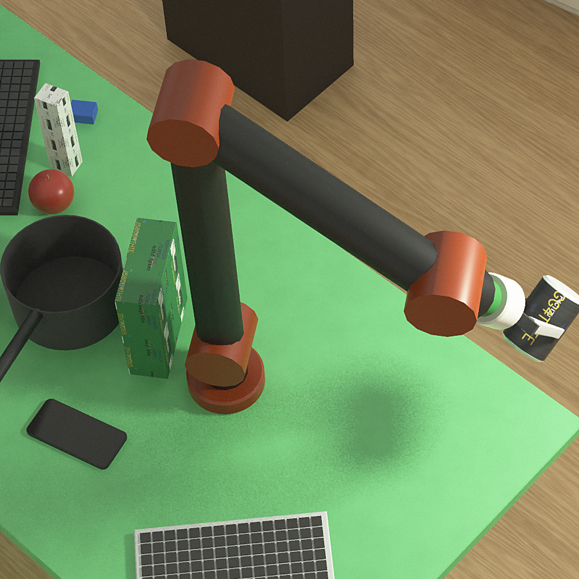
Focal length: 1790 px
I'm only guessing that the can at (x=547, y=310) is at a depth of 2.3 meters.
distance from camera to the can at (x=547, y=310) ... 2.59 meters
